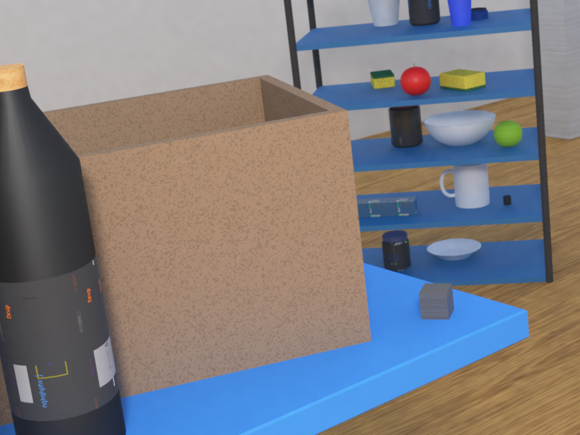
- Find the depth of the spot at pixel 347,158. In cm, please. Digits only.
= 103.6
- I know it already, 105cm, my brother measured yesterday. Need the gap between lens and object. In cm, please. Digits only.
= 105
